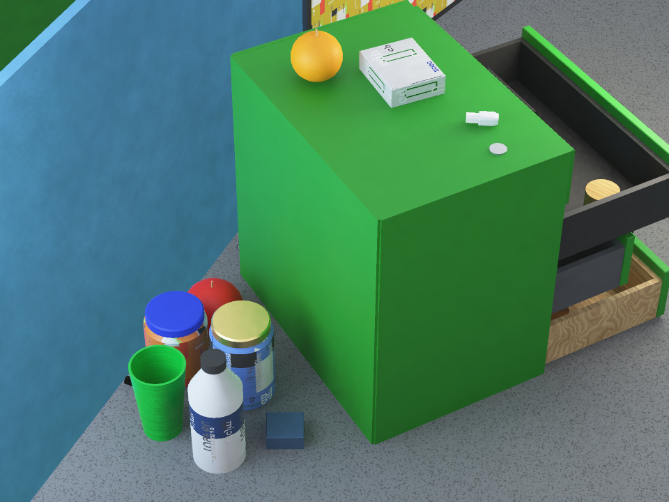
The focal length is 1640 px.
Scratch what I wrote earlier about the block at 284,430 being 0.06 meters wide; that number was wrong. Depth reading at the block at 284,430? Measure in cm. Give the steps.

True size: about 4.6 cm
Opposite edges: (266, 430), (303, 430)
Size in the image = 303 - 266 = 37 px
Distance = focal length * true size / size in the image = 1640 * 4.6 / 37 = 203.9 cm
